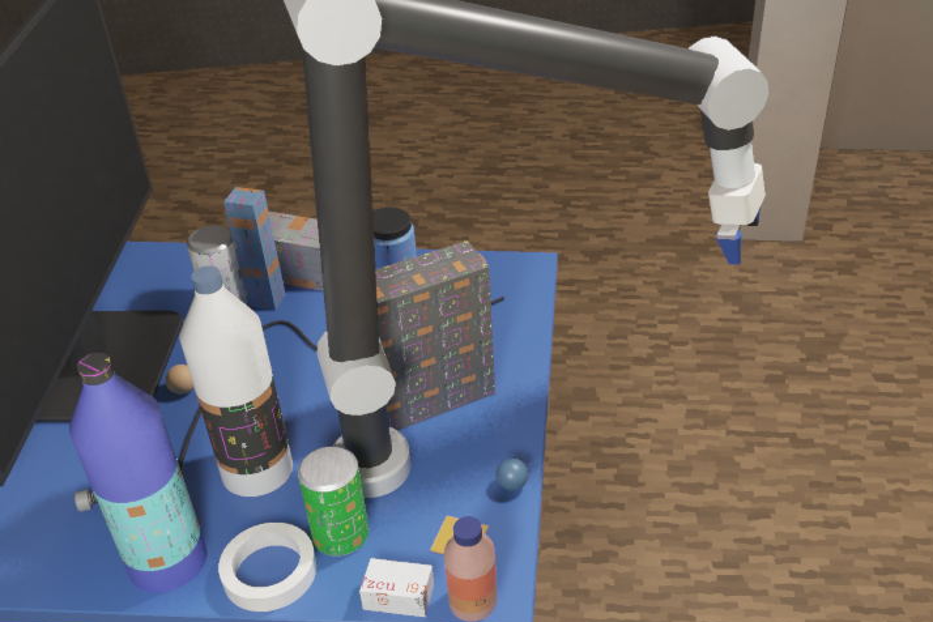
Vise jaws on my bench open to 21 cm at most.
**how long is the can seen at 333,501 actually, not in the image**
The longest visible dimension of the can seen at 333,501 is 13.2 cm.

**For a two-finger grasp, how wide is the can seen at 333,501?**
In reality, the can seen at 333,501 is 6.2 cm wide.

